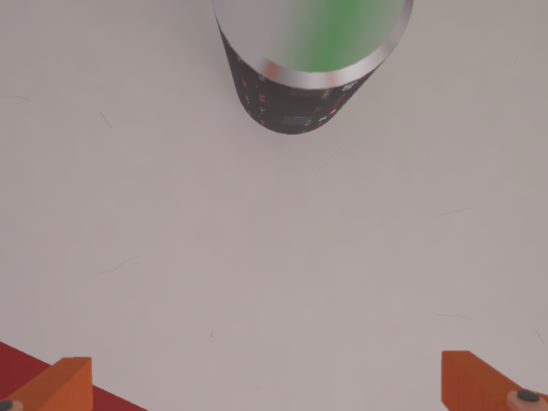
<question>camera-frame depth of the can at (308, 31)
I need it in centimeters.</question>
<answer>13.9 centimetres</answer>
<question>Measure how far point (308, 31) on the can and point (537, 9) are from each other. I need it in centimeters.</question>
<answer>20.1 centimetres</answer>
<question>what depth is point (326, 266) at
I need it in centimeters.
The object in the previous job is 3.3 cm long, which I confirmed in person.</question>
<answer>26.4 centimetres</answer>
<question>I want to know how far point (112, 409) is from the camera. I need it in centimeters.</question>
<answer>116.7 centimetres</answer>
